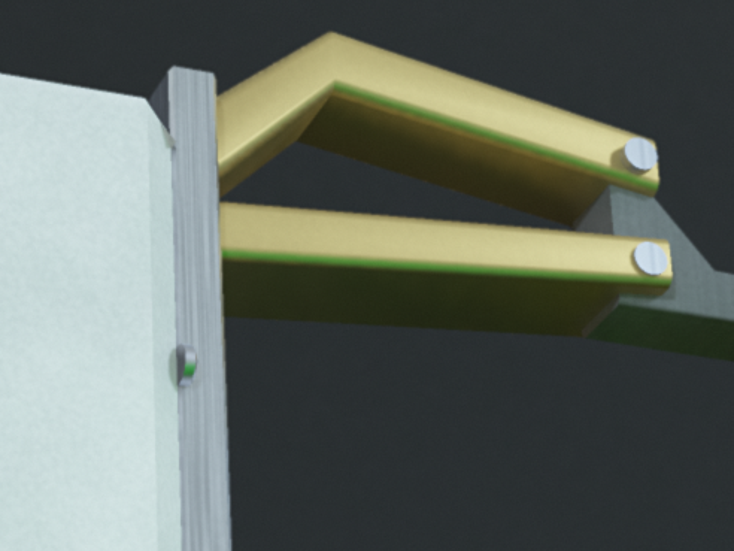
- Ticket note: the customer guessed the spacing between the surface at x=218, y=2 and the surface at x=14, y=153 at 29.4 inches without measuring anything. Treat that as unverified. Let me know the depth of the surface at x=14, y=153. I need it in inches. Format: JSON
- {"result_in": 15.3}
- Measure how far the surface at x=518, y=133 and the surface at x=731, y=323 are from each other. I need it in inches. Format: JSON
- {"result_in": 1.4}
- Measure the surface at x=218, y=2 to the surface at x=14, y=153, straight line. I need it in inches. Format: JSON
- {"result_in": 37.3}
